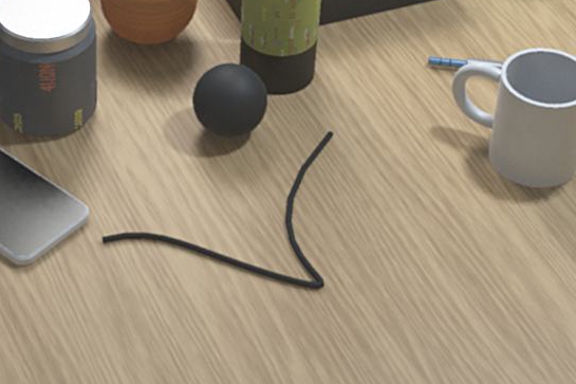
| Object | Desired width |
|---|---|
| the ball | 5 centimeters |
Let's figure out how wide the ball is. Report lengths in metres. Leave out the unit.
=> 0.06
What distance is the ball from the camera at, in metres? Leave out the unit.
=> 1.43
